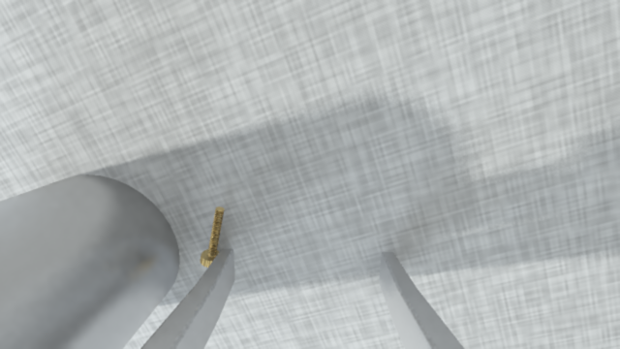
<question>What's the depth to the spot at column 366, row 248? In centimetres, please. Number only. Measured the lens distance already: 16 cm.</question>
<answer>16</answer>
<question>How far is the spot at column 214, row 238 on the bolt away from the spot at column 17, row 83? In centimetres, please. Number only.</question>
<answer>13</answer>
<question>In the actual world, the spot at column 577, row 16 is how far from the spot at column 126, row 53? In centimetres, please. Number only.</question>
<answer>20</answer>
